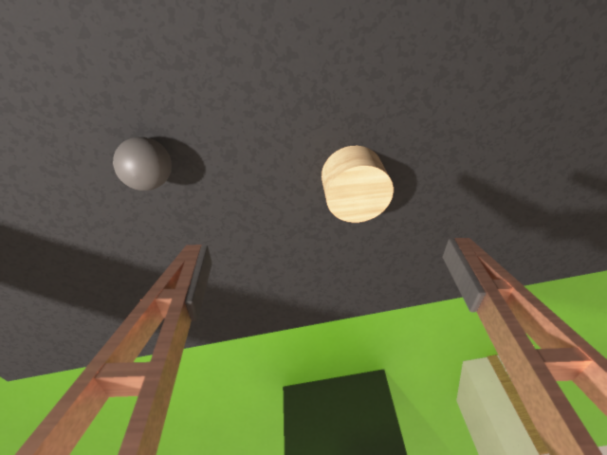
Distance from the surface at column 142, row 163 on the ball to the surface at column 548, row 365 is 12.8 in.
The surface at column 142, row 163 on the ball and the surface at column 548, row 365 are 12.8 in apart.
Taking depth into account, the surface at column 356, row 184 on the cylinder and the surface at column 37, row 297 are 18.7 in apart.
